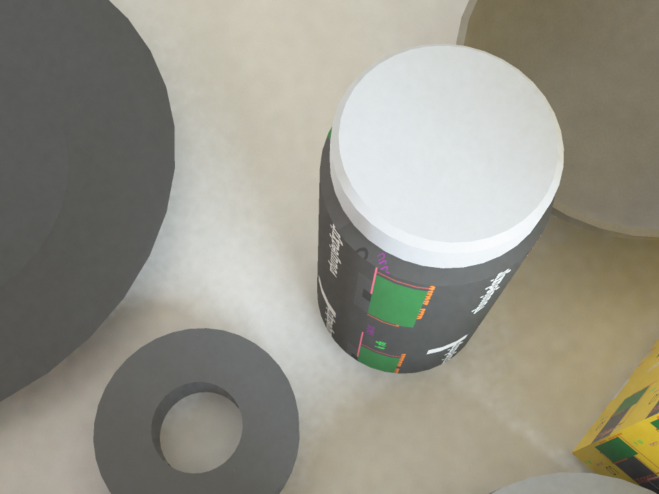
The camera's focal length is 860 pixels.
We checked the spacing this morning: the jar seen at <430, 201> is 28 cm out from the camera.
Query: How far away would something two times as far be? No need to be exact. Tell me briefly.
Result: That would be 56 cm.
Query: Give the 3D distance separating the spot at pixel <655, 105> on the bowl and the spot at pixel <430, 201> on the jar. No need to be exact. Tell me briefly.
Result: 27 cm
